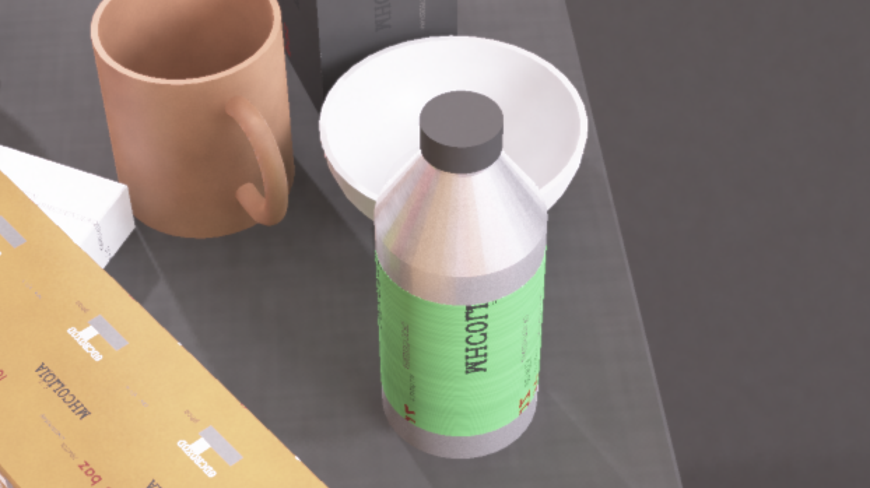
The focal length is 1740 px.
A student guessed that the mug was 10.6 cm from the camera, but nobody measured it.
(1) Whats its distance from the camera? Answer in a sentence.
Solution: The mug sits about 74.5 cm away.
